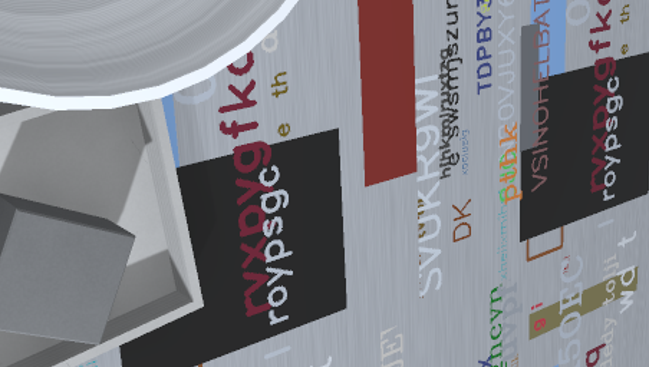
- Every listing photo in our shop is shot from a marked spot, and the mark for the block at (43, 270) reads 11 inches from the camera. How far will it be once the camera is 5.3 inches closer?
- 5.7 inches
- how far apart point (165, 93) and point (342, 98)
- ~5.1 inches
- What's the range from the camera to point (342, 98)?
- ~14.7 inches
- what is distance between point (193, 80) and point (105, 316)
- ~3.5 inches
